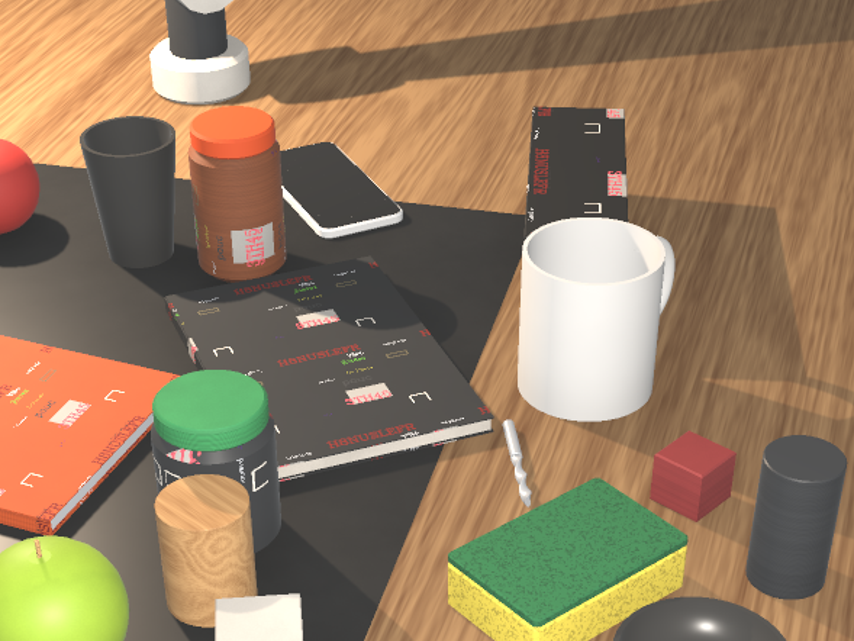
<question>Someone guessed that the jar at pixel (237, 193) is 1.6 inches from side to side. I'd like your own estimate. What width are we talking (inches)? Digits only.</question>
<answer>2.5</answer>
